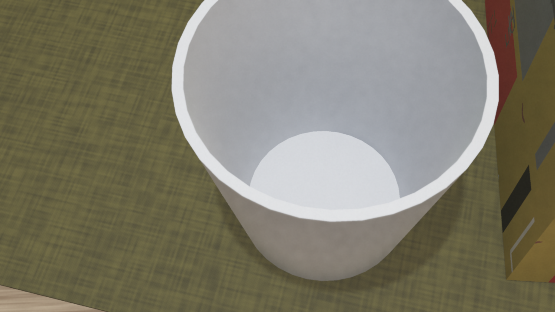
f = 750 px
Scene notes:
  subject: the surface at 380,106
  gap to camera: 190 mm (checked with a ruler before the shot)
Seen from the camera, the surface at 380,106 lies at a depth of 190 mm.
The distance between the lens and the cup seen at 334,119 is 201 mm.
